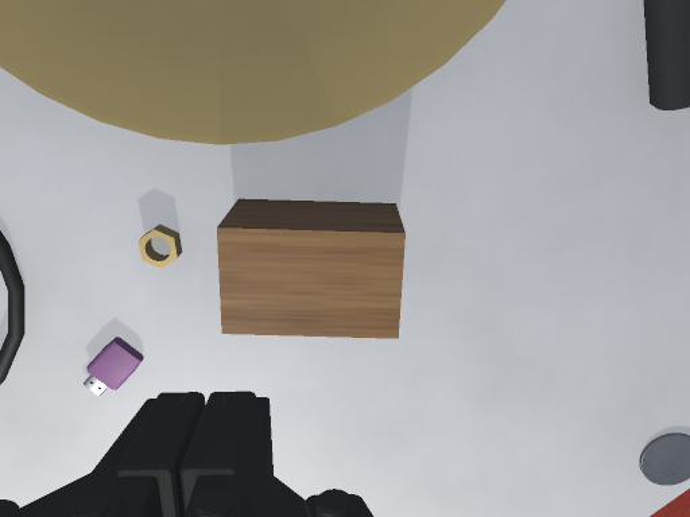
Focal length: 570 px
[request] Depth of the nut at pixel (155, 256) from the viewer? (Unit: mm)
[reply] 207mm
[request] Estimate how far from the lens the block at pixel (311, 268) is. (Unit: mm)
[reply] 174mm
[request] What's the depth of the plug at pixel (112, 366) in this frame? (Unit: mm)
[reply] 221mm
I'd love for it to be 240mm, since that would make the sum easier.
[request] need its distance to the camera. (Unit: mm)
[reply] 221mm
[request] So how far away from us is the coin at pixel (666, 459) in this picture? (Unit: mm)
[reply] 239mm
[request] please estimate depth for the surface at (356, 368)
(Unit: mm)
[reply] 227mm
